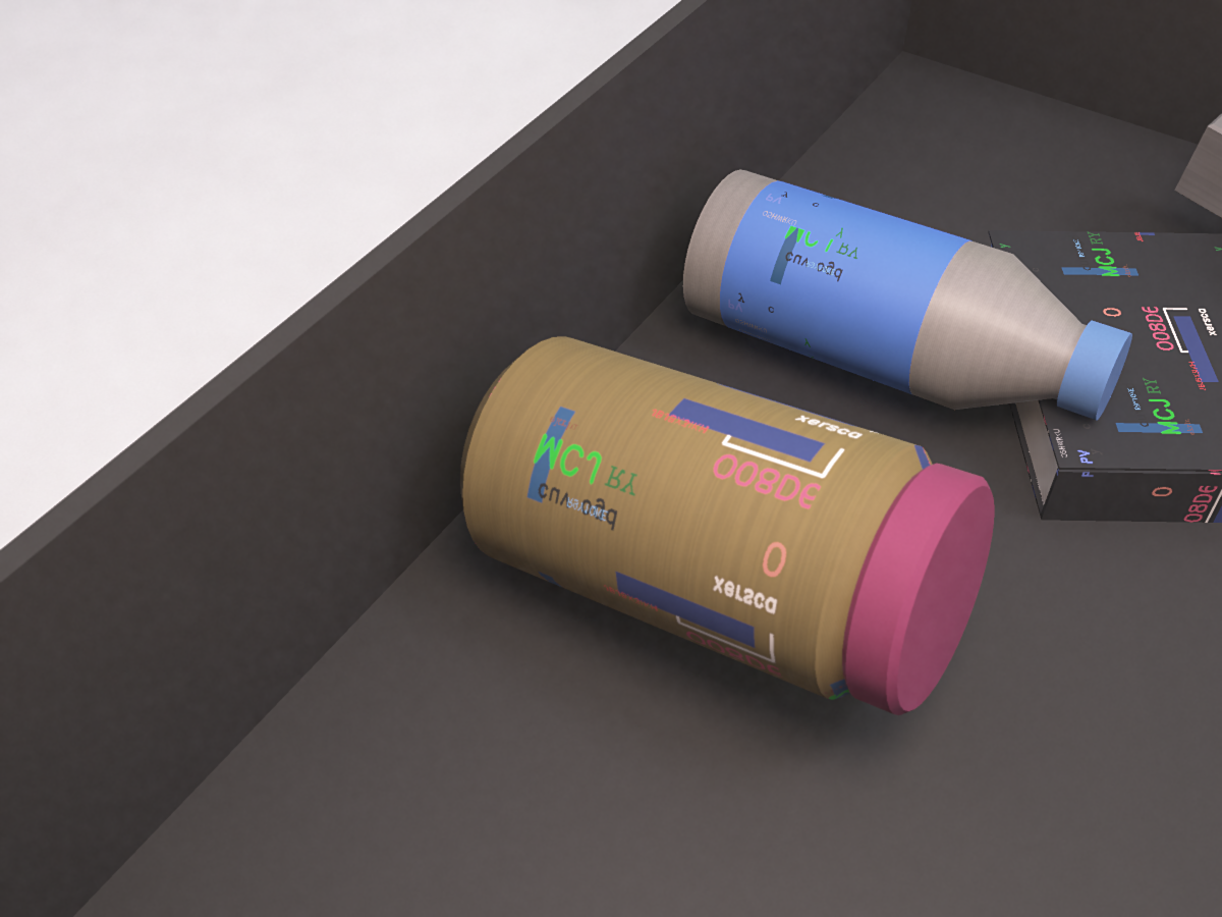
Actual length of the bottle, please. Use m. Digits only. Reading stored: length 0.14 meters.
0.14
